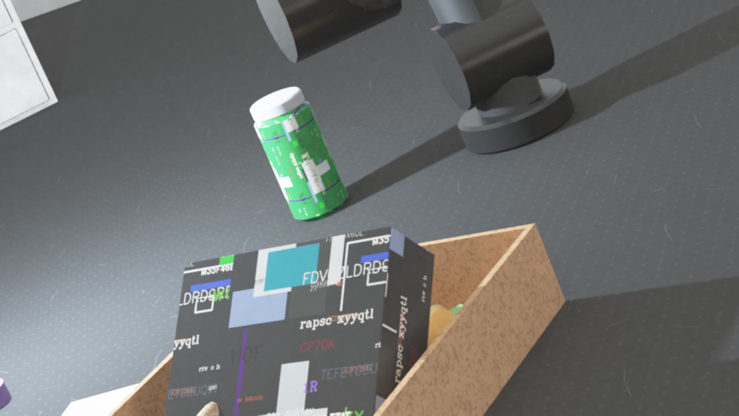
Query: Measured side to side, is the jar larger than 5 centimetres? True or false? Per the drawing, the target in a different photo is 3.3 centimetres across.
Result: true
